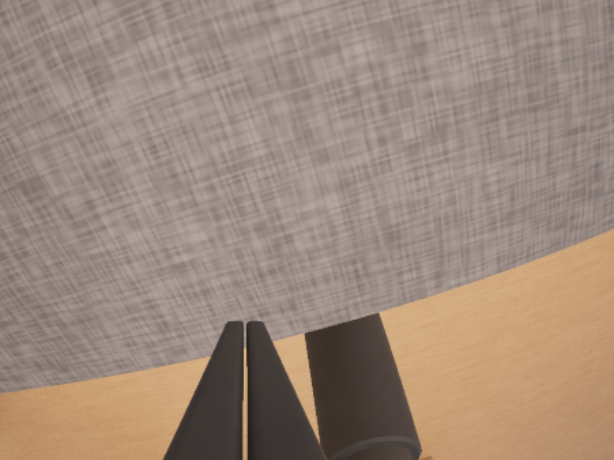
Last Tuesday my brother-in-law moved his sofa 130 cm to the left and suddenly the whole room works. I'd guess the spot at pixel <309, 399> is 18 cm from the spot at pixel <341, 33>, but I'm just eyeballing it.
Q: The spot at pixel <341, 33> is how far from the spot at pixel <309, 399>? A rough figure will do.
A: 172 cm
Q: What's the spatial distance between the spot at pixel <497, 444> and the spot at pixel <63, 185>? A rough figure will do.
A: 256 cm
